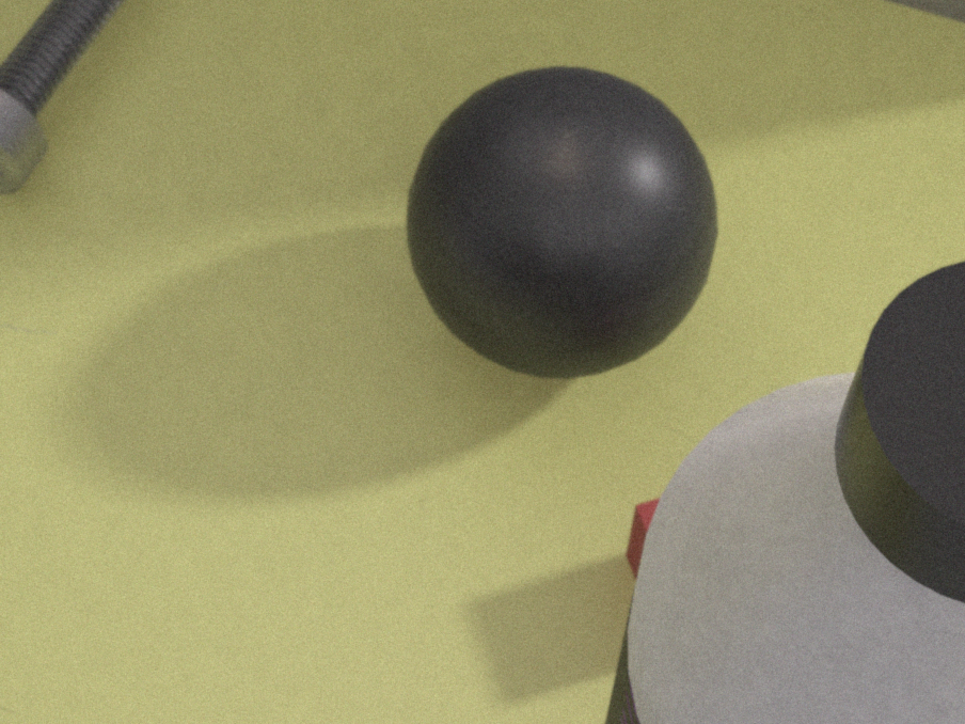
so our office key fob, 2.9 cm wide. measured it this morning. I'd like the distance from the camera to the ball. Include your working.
Physical size ≈ 5.5 cm
Opposite edges: (406, 222), (717, 222)
Size in the image = 717 - 406 = 311 px
Focal length ≈ 1720 px
Depth = focal length × physical size / size in the image = 1720 × 5.5 / 311 = 30.4 cm
